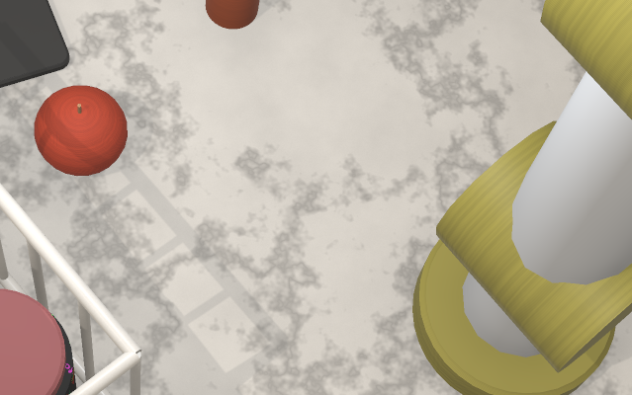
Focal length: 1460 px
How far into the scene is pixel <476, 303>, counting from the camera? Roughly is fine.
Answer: In camera coordinates, pixel <476, 303> has a depth of 97 centimeters.
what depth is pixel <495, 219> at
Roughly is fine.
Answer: The scene depth at pixel <495, 219> is 87 centimeters.
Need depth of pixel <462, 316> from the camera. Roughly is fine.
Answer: Measured from the camera, pixel <462, 316> is 100 centimeters away.
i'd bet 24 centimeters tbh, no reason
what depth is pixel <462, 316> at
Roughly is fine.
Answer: The depth of pixel <462, 316> is 100 centimeters.
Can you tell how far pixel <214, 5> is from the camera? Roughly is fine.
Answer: Relative to the camera, pixel <214, 5> sits at a depth of 108 centimeters.
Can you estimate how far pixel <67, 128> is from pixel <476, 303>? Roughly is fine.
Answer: The distance from pixel <476, 303> to pixel <67, 128> is 30 centimeters.
